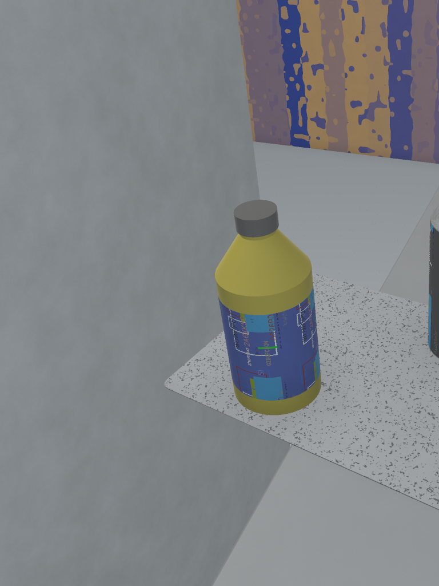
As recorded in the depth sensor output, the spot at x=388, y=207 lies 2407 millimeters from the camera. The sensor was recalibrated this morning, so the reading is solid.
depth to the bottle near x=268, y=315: 451 millimeters.
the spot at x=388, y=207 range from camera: 2407 millimeters.
